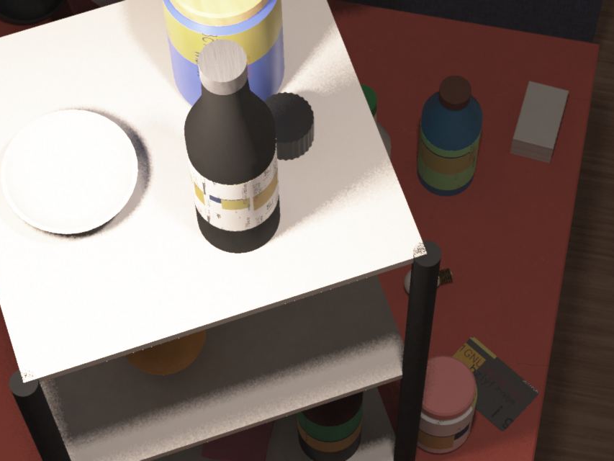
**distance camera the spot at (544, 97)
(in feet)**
approximately 6.5 feet

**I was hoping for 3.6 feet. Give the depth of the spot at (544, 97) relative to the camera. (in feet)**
approximately 6.5 feet

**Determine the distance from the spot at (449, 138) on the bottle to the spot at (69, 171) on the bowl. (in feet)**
approximately 1.7 feet

